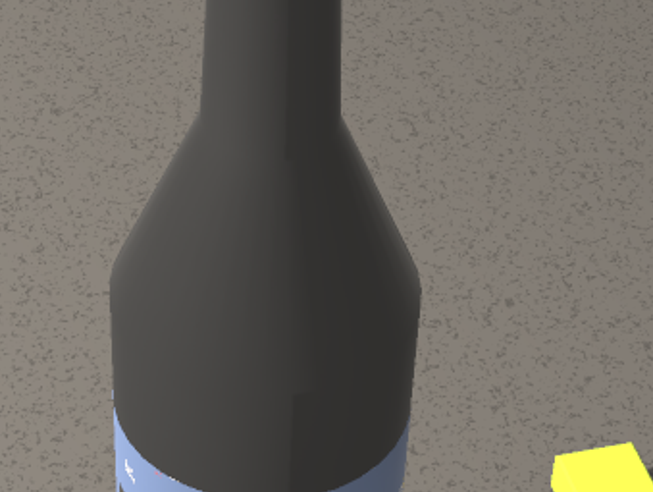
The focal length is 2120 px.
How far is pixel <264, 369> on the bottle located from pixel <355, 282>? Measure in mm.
~29 millimeters
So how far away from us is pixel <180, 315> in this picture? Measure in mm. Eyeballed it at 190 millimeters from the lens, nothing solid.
~487 millimeters
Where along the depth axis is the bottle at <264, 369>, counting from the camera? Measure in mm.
~484 millimeters
